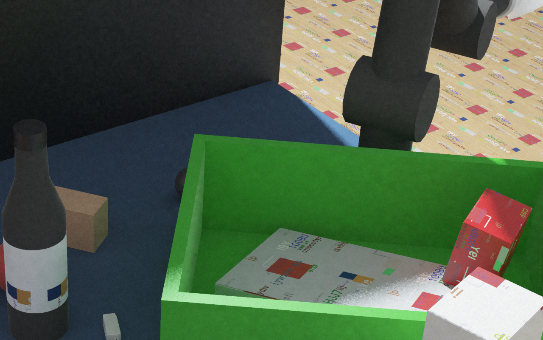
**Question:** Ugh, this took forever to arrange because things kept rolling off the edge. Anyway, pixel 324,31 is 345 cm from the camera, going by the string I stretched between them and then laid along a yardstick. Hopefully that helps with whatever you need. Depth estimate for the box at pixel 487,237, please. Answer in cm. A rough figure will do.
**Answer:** 98 cm

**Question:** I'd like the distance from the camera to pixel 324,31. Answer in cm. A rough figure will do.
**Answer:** 345 cm

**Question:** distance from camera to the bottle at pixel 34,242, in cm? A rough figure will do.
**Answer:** 92 cm

